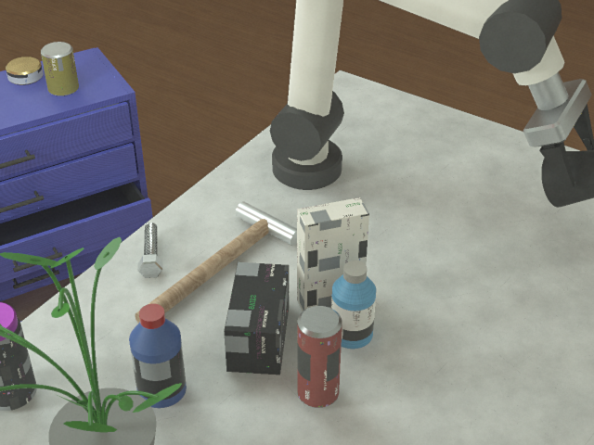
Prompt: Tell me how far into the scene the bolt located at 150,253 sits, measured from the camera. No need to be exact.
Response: 1.38m.

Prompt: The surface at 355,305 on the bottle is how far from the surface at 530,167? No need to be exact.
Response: 0.53m.

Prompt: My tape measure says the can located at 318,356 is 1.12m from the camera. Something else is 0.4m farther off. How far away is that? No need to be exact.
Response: 1.52m.

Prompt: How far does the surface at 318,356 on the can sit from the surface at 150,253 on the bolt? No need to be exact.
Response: 0.37m.

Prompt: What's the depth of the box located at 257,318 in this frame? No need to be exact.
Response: 1.2m.

